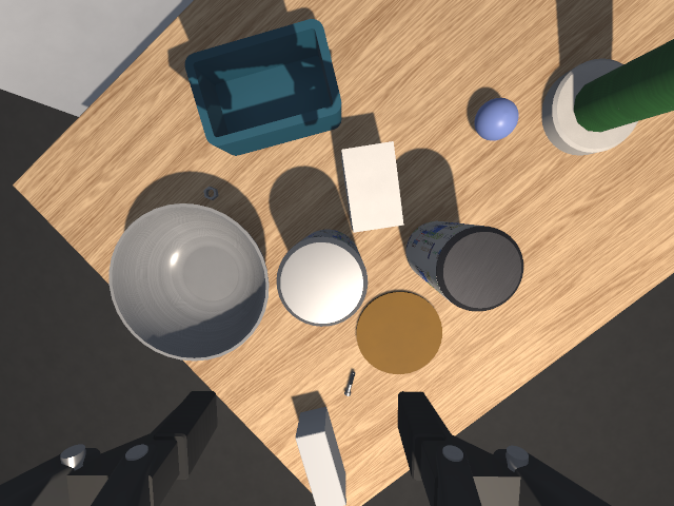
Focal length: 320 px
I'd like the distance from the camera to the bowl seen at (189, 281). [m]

0.361 m.

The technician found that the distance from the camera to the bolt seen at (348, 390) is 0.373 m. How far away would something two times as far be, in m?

0.746 m.

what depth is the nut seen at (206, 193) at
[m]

0.347 m.

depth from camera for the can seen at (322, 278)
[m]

0.25 m.

